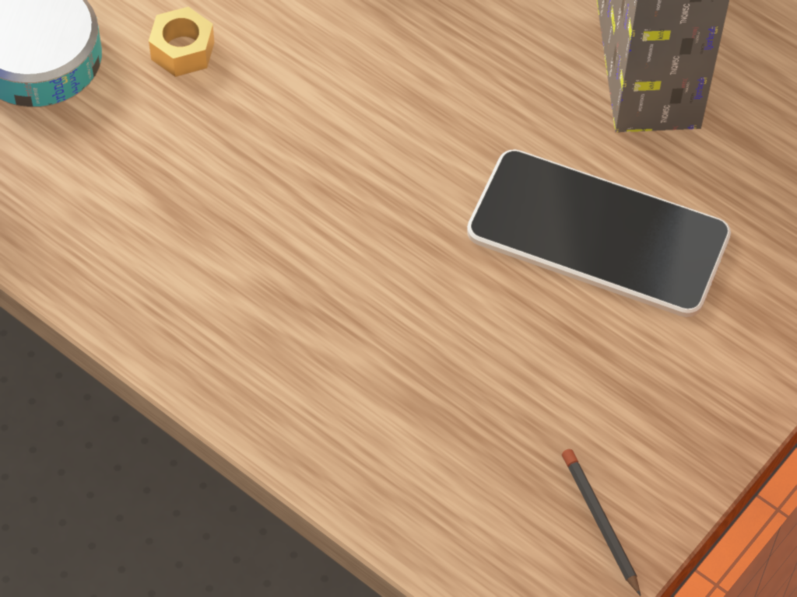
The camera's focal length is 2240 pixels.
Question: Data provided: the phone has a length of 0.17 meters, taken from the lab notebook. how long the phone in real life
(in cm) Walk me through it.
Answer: Real span ≈ 17.0 cm (from the question)
No estimate is needed, so the answer is 17.0 cm.
